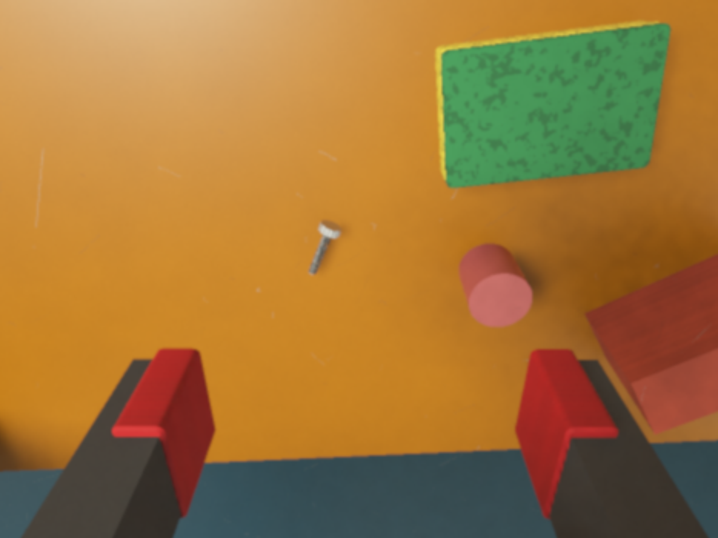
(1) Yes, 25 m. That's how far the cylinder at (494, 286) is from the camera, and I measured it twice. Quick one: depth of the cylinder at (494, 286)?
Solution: Roughly 25 centimeters. The 25 m figure must have the wrong number or unit.
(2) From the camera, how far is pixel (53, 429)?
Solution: approx. 35 centimeters
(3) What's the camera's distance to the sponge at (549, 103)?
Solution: approx. 22 centimeters
